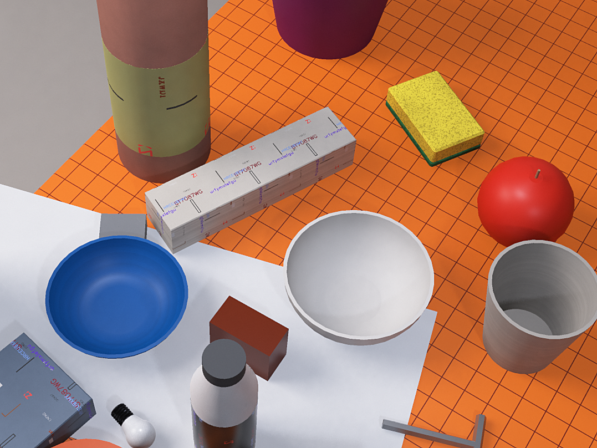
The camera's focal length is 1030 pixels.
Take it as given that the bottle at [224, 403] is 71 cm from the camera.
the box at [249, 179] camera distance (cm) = 91
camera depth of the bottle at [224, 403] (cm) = 71
